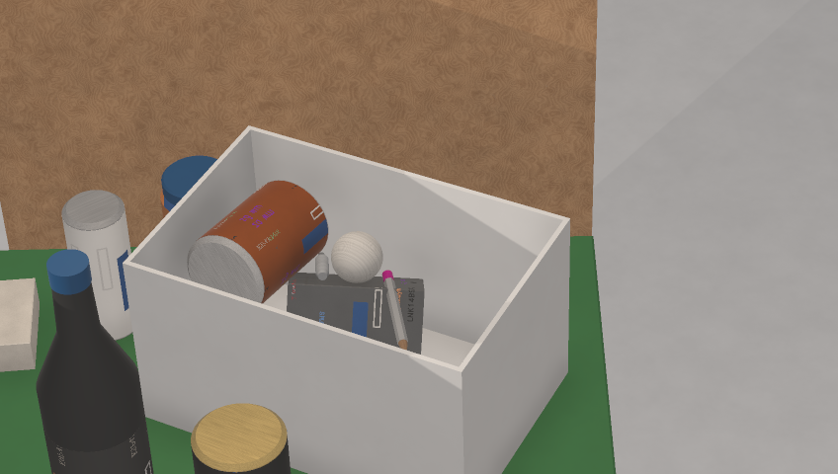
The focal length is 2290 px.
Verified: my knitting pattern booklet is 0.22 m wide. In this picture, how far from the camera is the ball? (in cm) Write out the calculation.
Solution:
Actual span ≈ 4.1 cm
Endpoints: (338, 275), (374, 239)
Span in the image = sqrt((374 - 338)^2 + (275 - 239)^2) = 51 px
Distance = focal length * actual span / span in the image = 2290 * 4.1 / 51 = 184.1 cm
